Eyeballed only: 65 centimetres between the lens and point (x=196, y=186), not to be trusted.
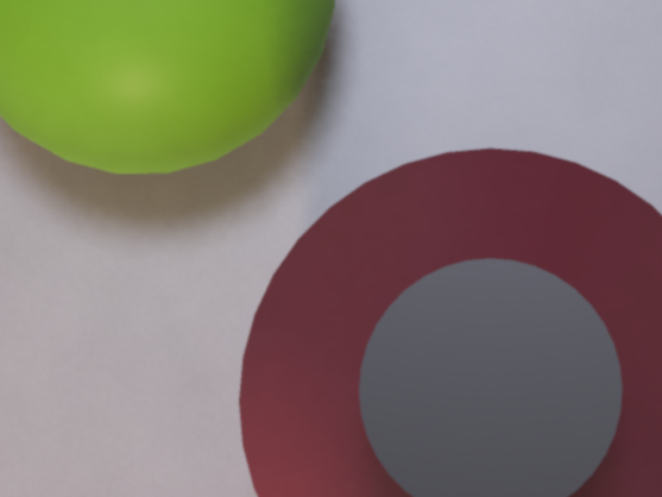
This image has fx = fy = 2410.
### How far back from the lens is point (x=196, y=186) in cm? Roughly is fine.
About 42 centimetres.

